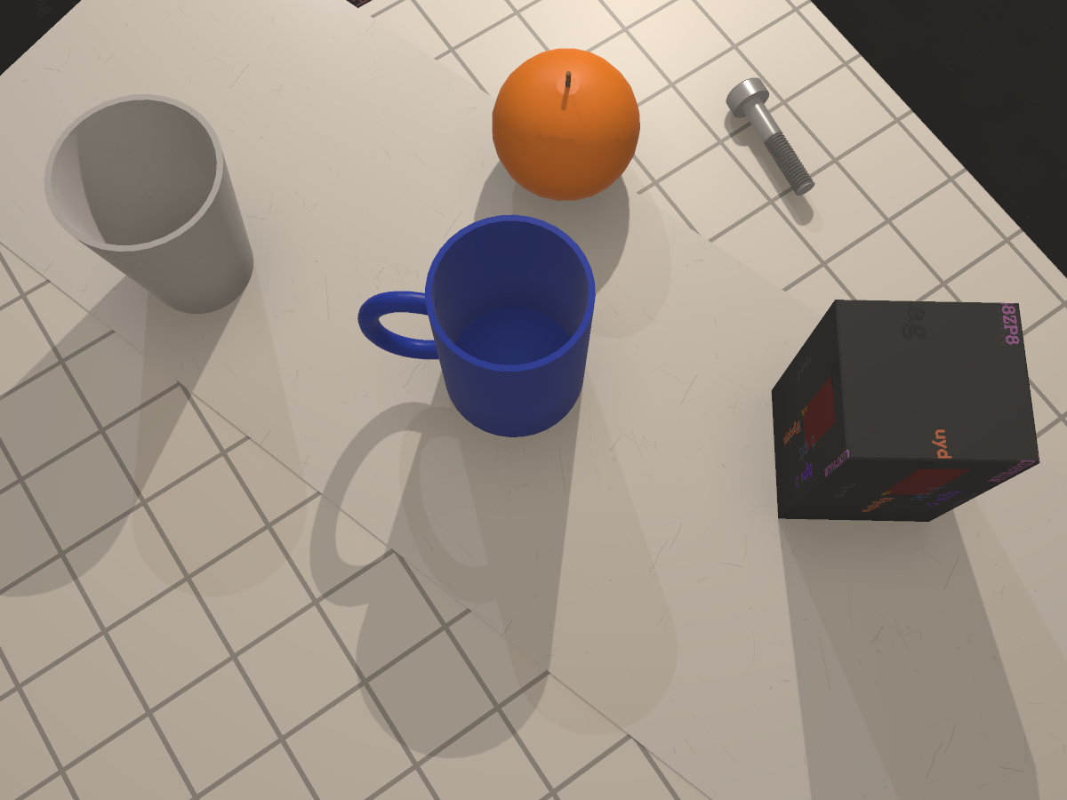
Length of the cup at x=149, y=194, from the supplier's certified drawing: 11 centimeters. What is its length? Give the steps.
Real size = 11.0 cm, as given
No estimate is needed, so the answer is 11.0 cm.
